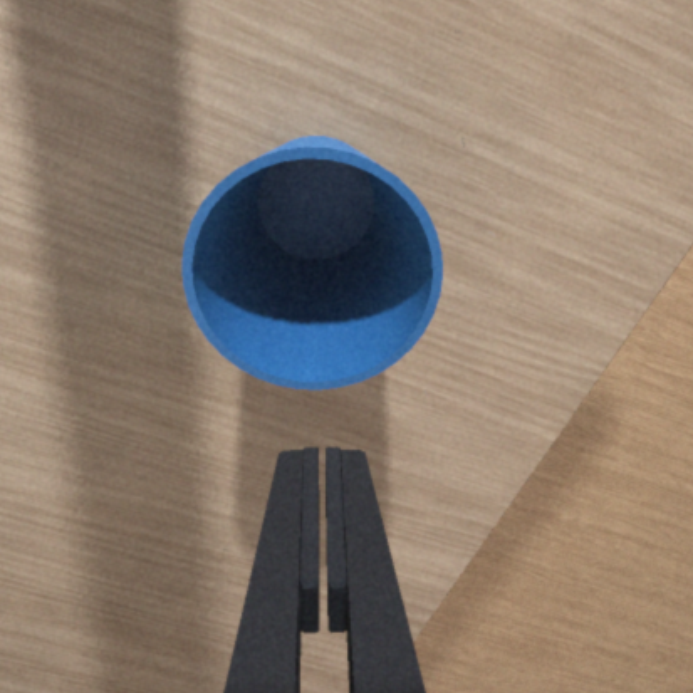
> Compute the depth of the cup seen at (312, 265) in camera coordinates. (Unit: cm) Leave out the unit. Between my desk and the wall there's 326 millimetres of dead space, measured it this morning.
25.5
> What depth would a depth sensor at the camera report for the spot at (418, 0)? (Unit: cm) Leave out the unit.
21.8
